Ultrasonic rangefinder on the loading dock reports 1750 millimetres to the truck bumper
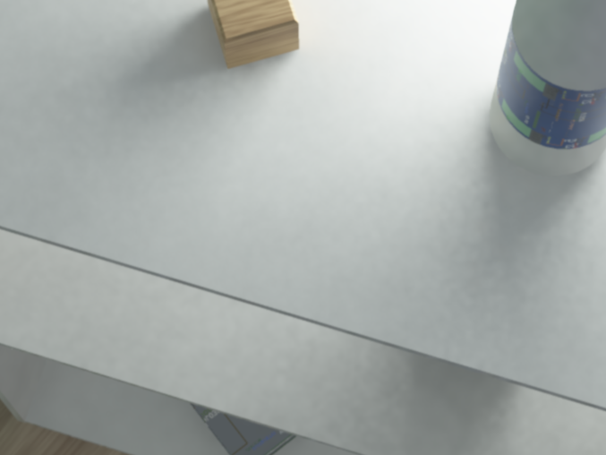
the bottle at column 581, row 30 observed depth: 754 millimetres.
